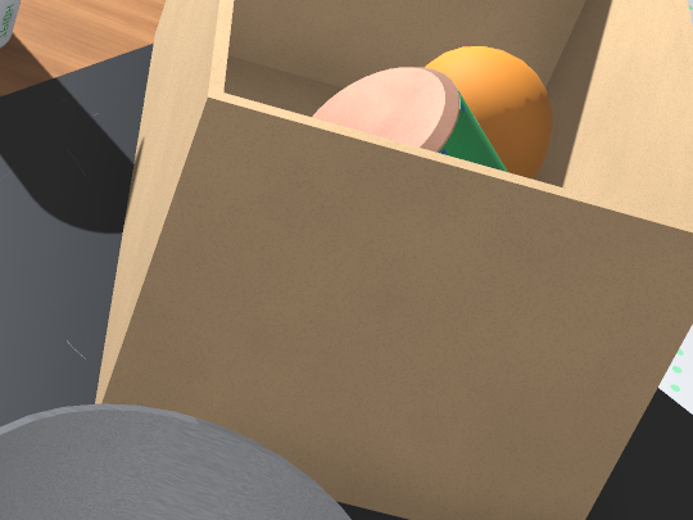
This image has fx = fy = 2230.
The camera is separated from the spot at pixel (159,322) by 83.8 cm.
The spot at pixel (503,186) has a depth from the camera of 79.7 cm.
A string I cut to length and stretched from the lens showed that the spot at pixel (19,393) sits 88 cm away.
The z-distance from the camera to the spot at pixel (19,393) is 88 cm.
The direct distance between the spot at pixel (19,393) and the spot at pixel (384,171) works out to 18.8 cm.
